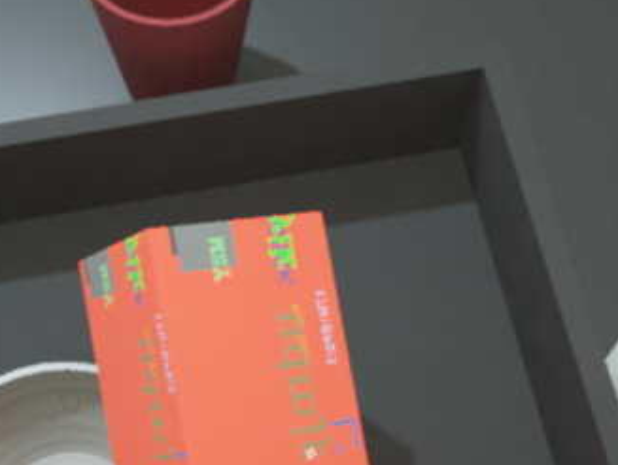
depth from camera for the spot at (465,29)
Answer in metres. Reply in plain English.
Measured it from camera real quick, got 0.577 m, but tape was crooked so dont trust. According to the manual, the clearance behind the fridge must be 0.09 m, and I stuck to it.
Depth: 0.681 m.
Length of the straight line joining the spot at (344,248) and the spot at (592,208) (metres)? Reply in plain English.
That's roughly 0.129 m.
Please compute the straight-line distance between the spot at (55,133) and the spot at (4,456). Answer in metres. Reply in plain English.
roughly 0.148 m
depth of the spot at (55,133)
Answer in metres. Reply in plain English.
Its depth is about 0.554 m.
